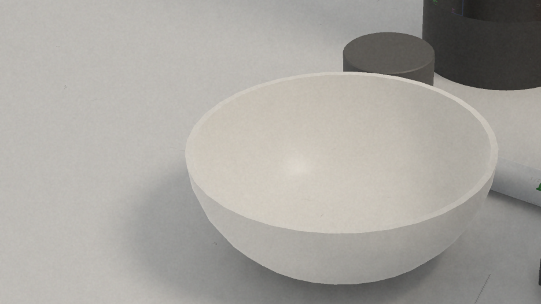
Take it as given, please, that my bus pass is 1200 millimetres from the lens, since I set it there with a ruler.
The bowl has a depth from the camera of 561 millimetres.
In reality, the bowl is 122 millimetres wide.
